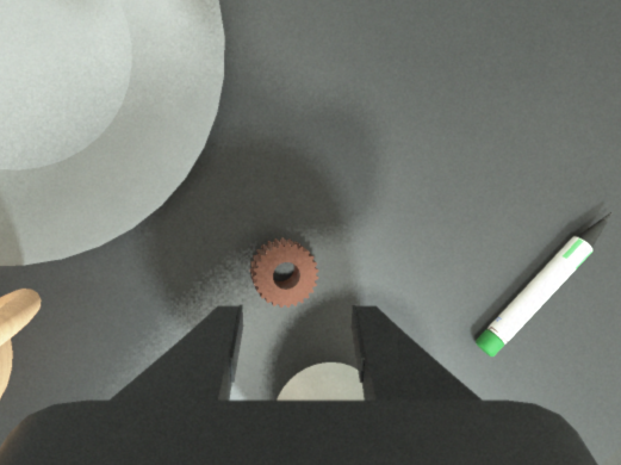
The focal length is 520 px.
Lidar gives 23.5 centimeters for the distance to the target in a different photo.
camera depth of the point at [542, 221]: 29.8 centimeters
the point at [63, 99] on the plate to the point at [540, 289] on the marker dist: 26 centimeters
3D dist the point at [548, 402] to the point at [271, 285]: 19.4 centimeters
